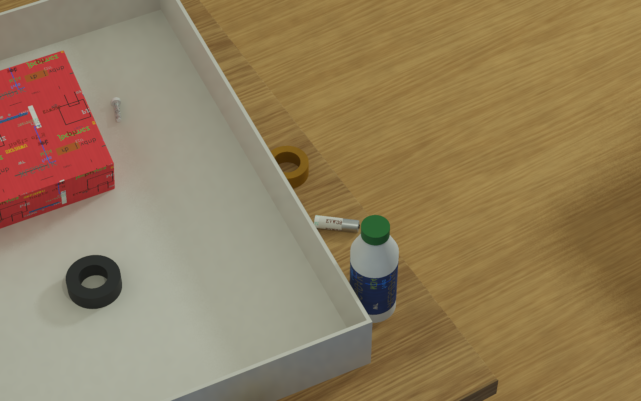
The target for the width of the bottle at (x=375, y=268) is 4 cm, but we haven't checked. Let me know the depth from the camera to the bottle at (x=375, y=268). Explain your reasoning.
Physical span ≈ 5.0 cm
Opposite edges: (350, 268), (397, 269)
Span in the image = sqrt((397 - 350)^2 + (269 - 268)^2) = 47 px
Focal length ≈ 1560 px
Depth = focal length * physical span / span in the image = 1560 * 5.0 / 47 = 166.0 cm
